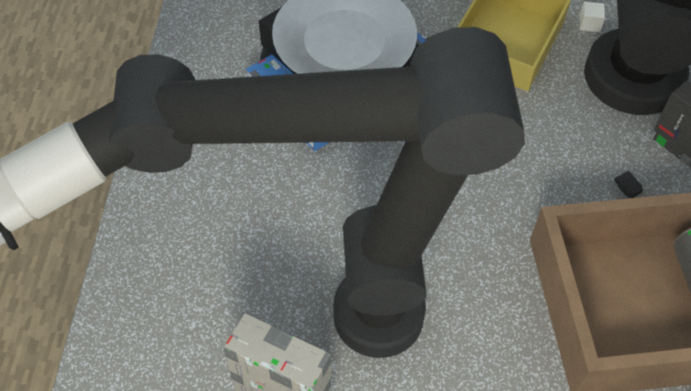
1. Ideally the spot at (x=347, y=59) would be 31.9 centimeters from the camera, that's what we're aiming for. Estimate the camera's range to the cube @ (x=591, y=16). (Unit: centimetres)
122.3
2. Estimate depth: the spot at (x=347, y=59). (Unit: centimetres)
110.6
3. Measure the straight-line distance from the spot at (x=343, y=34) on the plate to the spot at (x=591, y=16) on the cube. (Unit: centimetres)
36.4
